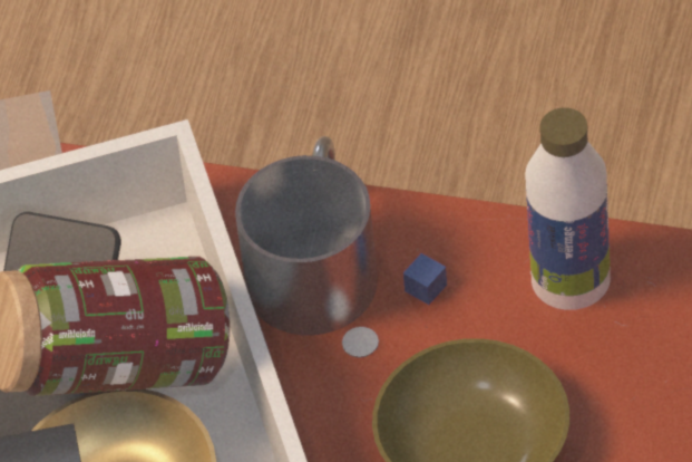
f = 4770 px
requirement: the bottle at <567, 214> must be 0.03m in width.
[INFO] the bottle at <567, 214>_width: 0.05m
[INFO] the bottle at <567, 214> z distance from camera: 3.04m
